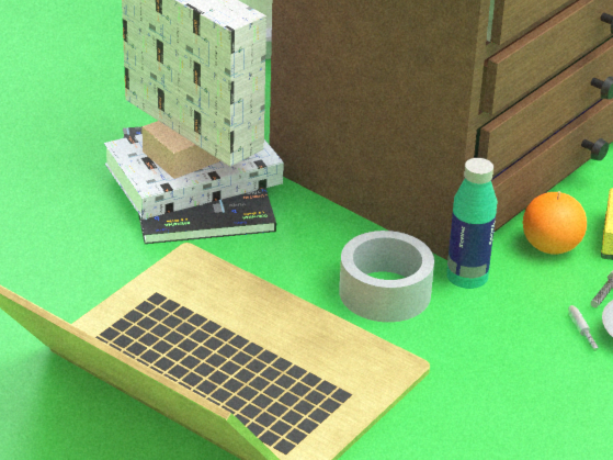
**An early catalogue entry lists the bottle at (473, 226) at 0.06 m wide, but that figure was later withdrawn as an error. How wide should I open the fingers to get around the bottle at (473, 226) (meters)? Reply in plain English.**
Maybe 0.04 m.

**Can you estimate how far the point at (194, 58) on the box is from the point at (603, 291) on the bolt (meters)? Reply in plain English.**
My estimate is 0.52 m.

